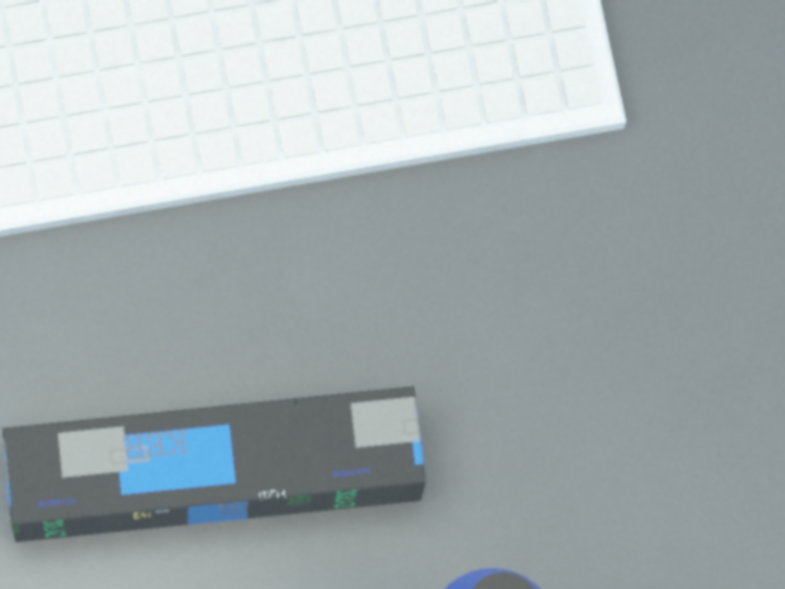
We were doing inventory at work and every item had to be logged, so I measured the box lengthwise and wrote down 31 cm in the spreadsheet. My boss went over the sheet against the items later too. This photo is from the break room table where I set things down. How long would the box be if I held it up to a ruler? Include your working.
Real size = 31.0 cm (as stated)
No estimate is needed, so the answer is 31.0 cm.
